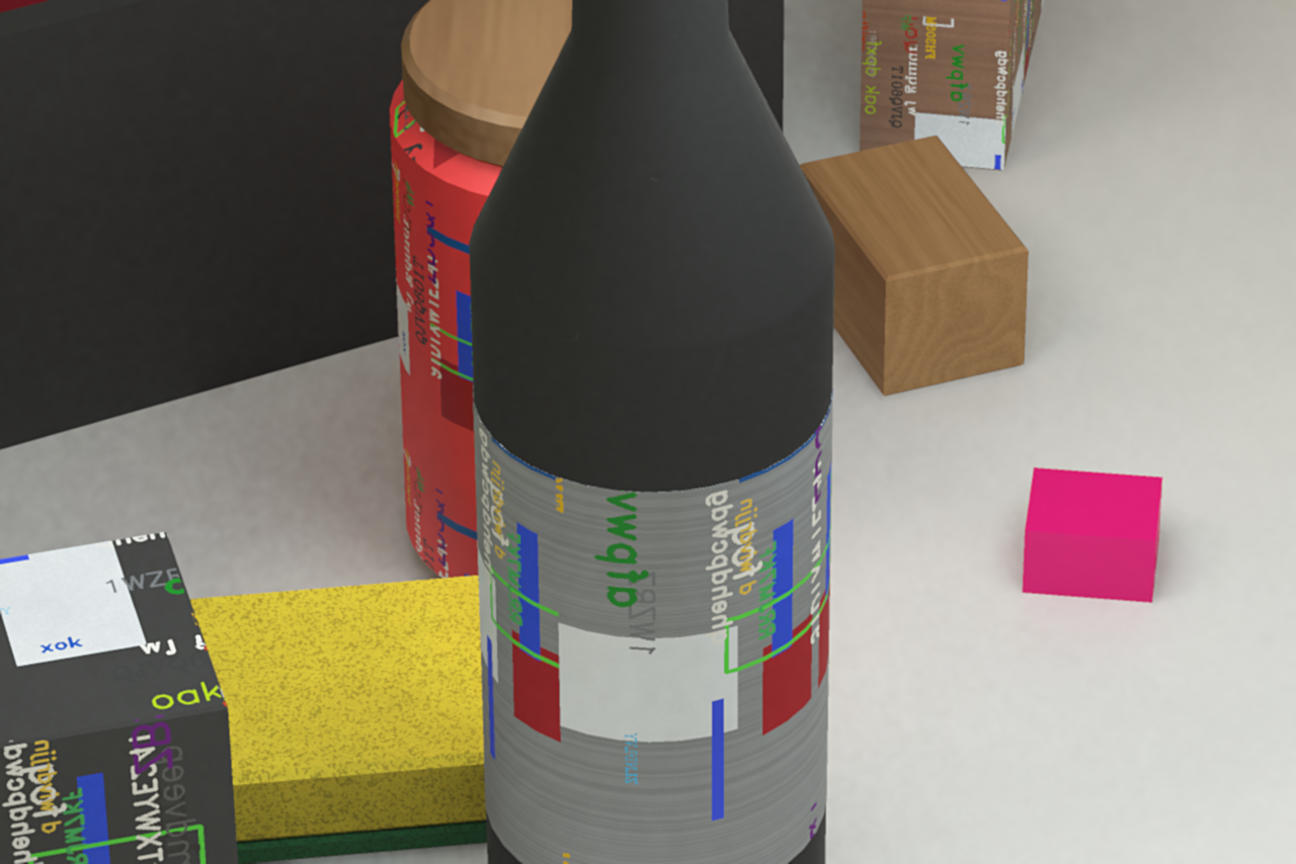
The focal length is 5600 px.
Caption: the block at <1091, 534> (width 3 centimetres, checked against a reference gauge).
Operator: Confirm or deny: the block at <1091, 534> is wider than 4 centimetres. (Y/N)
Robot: N.
